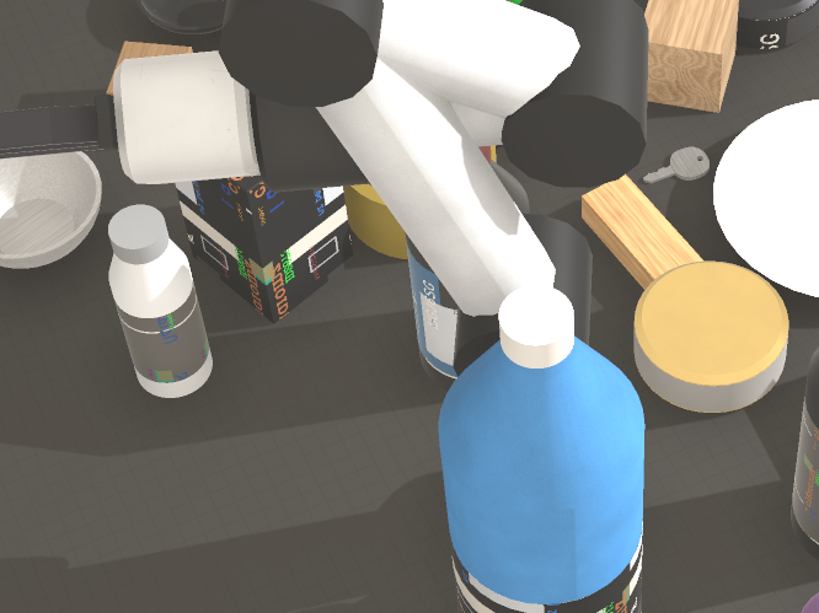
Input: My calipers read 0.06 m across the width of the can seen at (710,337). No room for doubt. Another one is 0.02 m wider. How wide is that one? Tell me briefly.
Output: That comes to 0.08 m.
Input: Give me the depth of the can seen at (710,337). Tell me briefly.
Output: Depth: 0.86 m.
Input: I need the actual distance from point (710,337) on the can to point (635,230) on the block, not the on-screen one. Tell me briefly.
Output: It comes to 0.07 m.
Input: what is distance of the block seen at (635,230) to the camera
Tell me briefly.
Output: The depth is 0.91 m.
